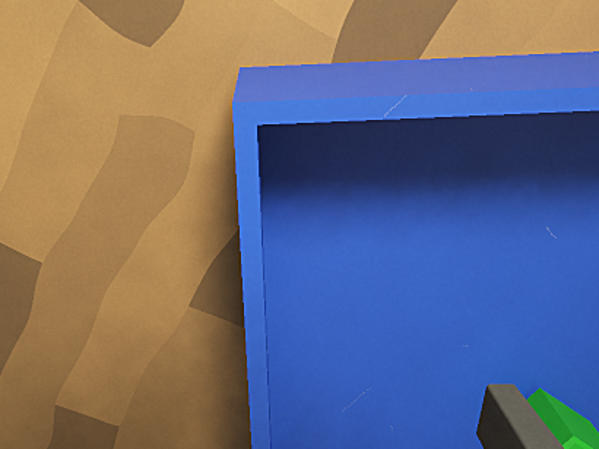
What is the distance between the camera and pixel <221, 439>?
~24.9cm

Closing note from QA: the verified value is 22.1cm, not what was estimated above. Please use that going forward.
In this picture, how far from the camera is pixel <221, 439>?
22.1cm

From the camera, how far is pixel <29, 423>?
~21.2cm

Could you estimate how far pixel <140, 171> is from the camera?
~17.6cm

